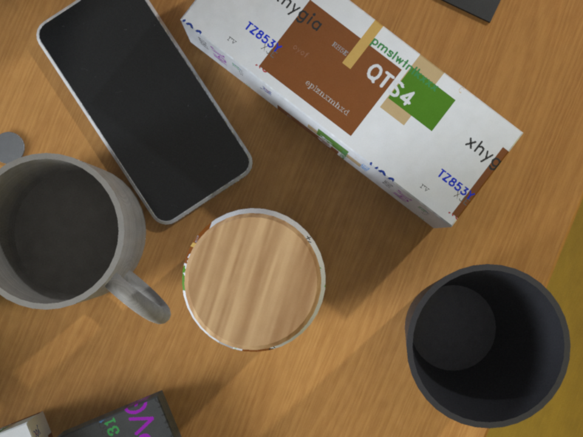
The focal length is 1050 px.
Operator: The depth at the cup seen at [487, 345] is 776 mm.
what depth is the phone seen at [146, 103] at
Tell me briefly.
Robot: Depth: 772 mm.
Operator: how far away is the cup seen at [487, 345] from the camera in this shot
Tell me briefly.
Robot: 776 mm.
